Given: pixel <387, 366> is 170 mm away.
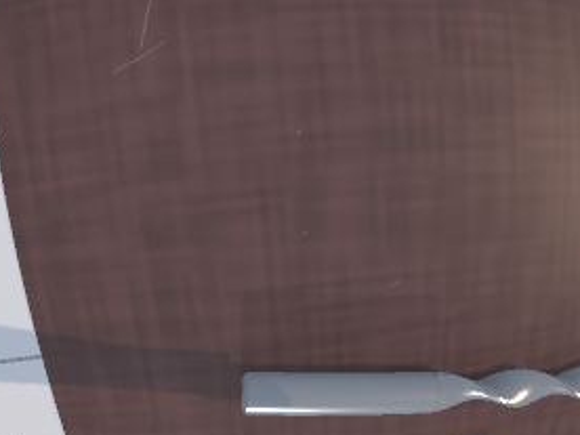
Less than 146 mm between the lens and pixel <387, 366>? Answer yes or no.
no
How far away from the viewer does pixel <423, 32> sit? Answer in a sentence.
The depth is 148 mm.
